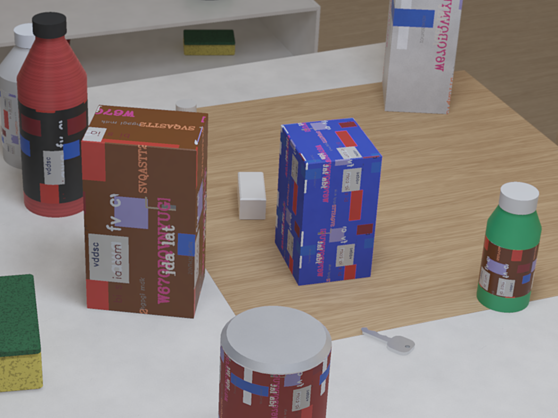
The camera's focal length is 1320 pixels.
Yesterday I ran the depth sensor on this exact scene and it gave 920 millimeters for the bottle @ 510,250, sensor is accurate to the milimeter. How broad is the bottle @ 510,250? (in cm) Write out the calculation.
Distance ≈ 92.0 cm (as stated)
Edges: (483, 243), (538, 251)
Size in the image = √((538 - 483)² + (251 - 243)²) = 56 px
Physical size = distance · size in the image / focal length = 92.0 · 56 / 1320 = 3.9 cm
